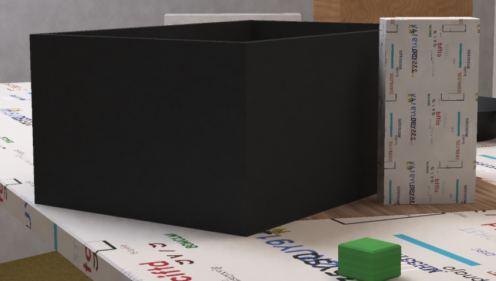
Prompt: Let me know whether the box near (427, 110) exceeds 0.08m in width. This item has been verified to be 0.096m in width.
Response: Yes

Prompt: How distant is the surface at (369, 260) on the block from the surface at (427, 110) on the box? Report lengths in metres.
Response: 0.309m

